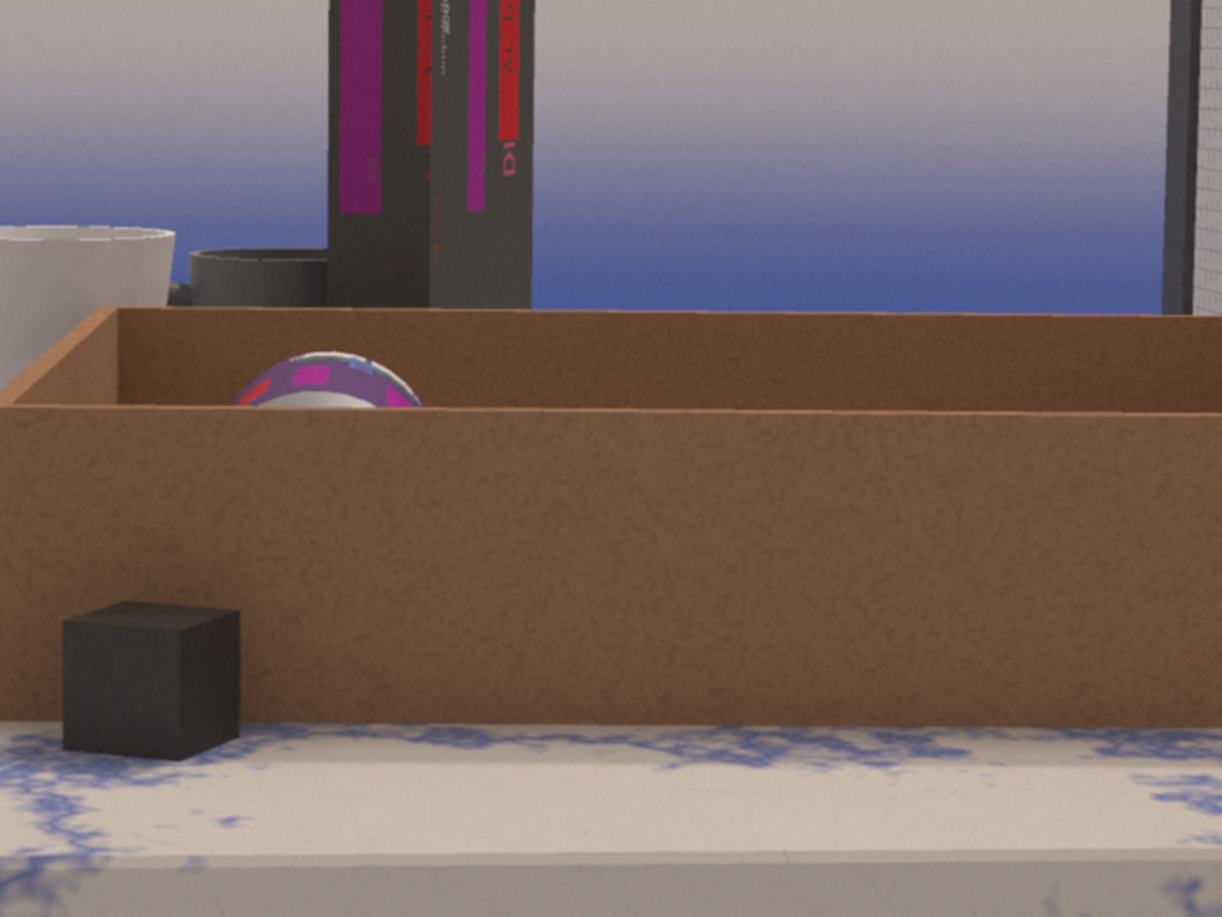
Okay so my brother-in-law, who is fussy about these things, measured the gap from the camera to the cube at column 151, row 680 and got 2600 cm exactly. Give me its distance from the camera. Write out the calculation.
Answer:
2600 cm can't be right, so I'll go by the picture.
Real size ≈ 4.1 cm
Opposite edges: (64, 680), (239, 680)
Size in pixels = 239 − 64 = 175 px
Focal length ≈ 3410 px
Depth = focal length × real size ÷ size in pixels = 3410 × 4.1 ÷ 175 = 79.9 cm
